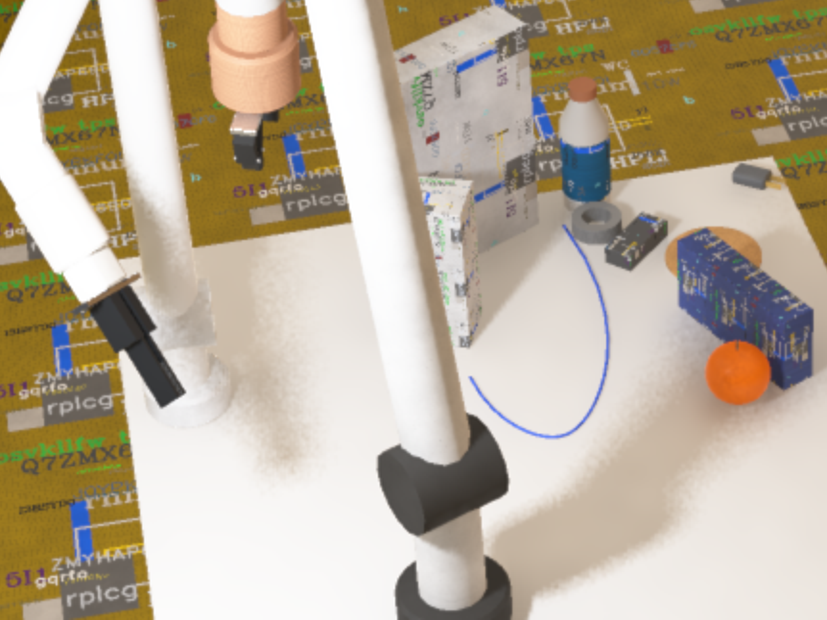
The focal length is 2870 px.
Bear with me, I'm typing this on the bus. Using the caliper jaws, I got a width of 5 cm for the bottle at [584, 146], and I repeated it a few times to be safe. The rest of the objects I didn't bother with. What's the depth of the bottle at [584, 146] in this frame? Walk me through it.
Actual span ≈ 5.0 cm, as given
Edge pixels: (560, 144), (608, 142)
Span in pixels = √((608 - 560)² + (144 - 142)²) = 48 px
Depth = focal length × actual span / span in pixels = 2870 × 5.0 / 48 = 299.0 cm
